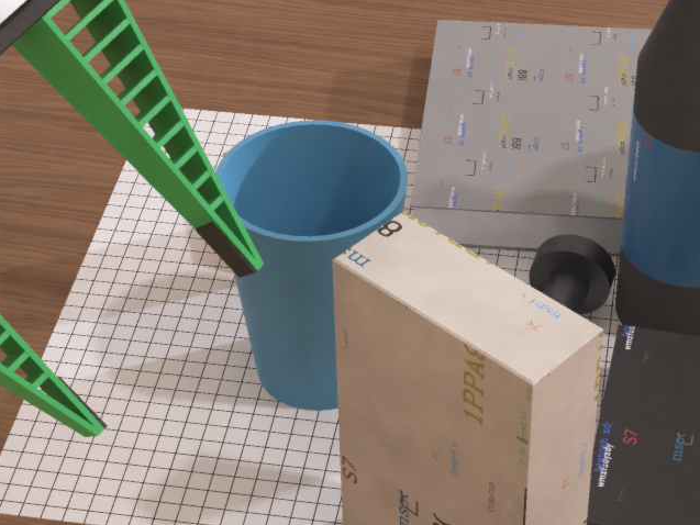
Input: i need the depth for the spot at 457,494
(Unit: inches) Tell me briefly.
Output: I'd say 27.7 in.
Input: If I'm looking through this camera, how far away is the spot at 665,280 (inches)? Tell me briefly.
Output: I'd say 33.2 in.
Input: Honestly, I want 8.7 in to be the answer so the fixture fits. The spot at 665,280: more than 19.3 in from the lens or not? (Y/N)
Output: Y.
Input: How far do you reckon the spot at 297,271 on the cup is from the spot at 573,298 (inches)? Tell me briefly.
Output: Close to 5.7 in.
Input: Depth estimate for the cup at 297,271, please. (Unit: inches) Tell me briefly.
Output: Approximately 30.7 in.
